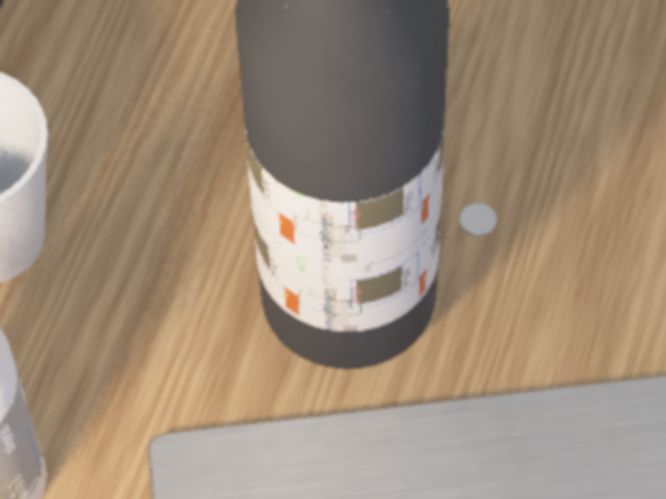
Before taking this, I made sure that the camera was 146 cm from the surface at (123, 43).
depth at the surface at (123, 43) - 146 cm
